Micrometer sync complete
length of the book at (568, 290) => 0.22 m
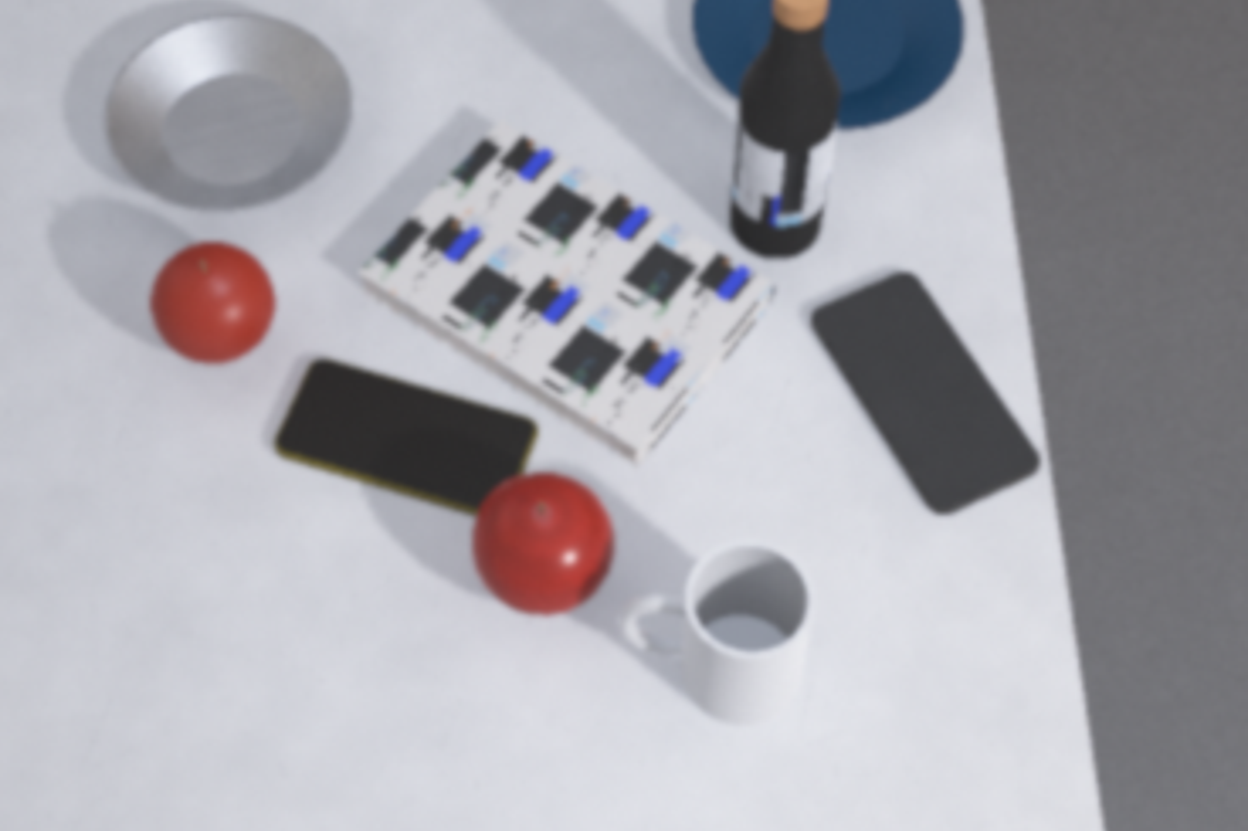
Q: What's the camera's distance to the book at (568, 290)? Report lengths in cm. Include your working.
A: Physical span ≈ 22.0 cm (as stated)
Endpoints: (427, 197), (710, 378)
Span in the image = sqrt((710 - 427)^2 + (378 - 197)^2) = 336 px
Focal length ≈ 2370 px
Distance from the camera = focal length * physical span / span in the image = 2370 * 22.0 / 336 = 155.2 cm
